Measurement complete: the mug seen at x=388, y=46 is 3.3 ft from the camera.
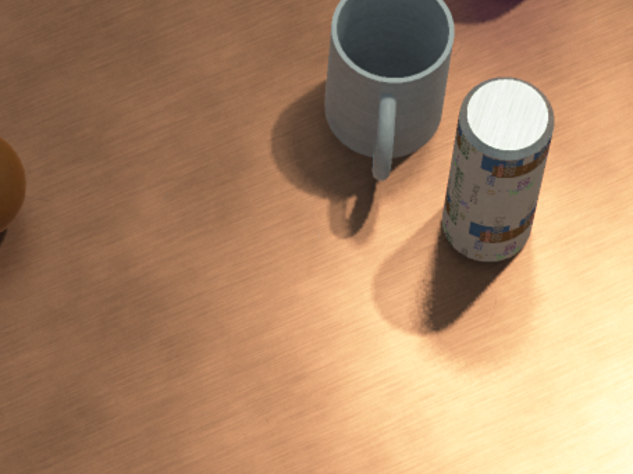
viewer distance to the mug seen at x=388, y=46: 3.3 ft
